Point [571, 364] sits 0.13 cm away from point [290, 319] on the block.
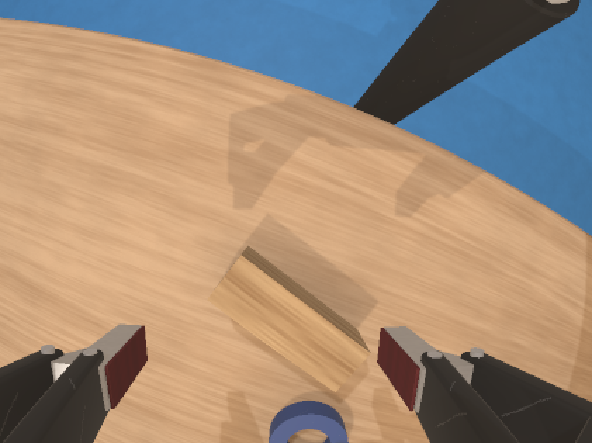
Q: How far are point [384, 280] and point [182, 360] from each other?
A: 14.9 cm
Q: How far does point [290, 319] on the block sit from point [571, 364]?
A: I think there's been a mix-up: it looks like 26 cm, not 0.13 cm.
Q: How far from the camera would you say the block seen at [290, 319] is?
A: 20.4 cm
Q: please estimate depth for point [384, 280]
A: 24.8 cm
